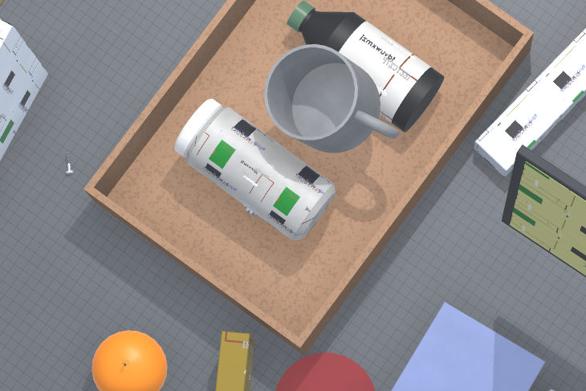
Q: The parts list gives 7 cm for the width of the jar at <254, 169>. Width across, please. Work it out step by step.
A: Actual size = 7.0 cm (as stated)
So the width is 7.0 cm.
